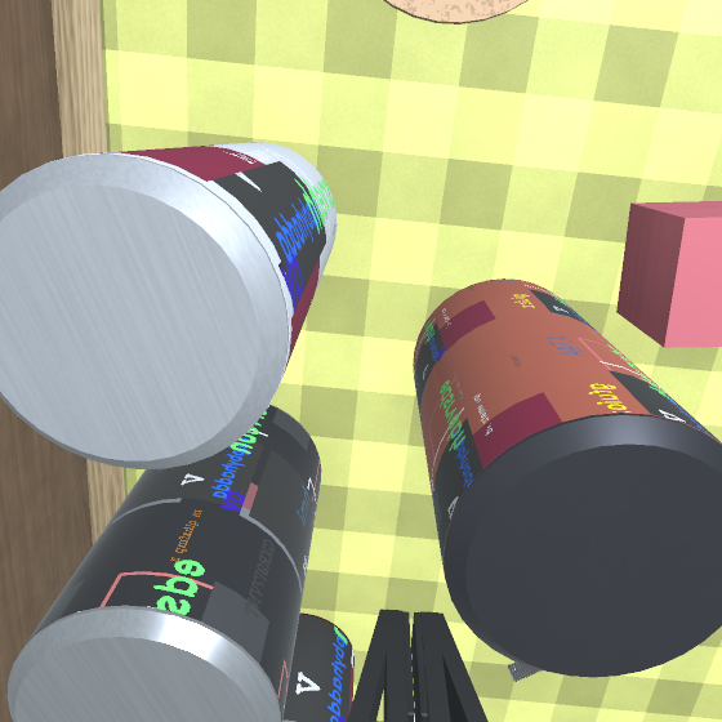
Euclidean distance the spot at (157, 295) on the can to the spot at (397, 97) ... 14.4 cm
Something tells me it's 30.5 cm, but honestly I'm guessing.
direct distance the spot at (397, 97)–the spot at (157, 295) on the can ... 14.4 cm
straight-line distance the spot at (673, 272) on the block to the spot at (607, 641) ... 11.1 cm
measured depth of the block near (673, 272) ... 18.3 cm
